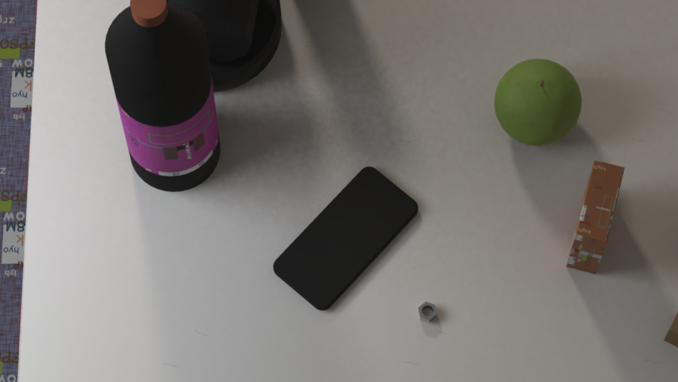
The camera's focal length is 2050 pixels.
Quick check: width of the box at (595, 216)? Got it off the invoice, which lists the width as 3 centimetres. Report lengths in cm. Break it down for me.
True size ≈ 3.0 cm, as given
There's nothing to calculate: the width is 3.0 cm.
